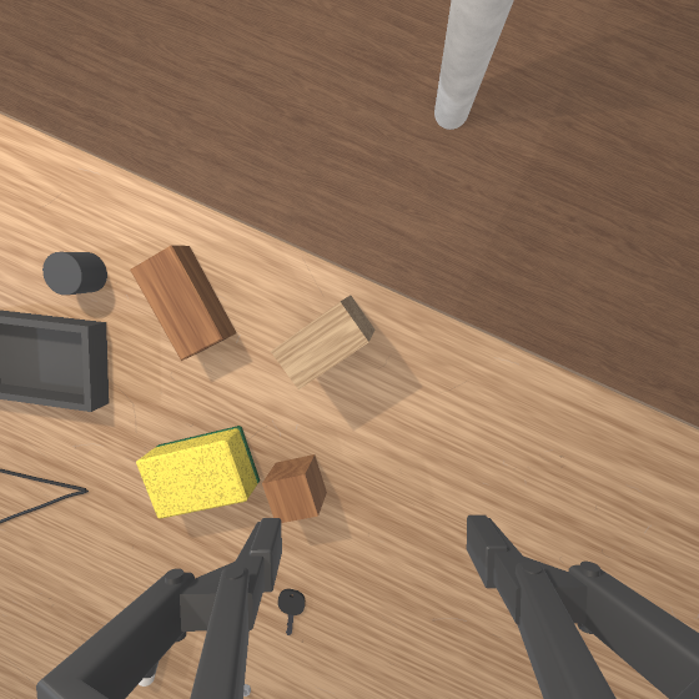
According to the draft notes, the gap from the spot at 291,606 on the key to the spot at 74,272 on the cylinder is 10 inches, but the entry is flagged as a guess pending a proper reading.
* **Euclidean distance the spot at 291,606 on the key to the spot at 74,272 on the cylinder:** 14.3 inches
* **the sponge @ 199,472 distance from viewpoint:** 15 inches
